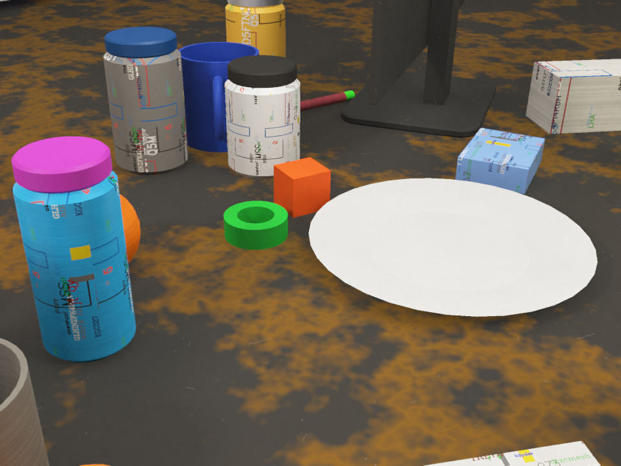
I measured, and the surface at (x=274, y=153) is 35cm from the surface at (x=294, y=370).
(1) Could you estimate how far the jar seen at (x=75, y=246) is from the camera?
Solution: ~49.6cm
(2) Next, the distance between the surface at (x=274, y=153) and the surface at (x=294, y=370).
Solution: 35cm
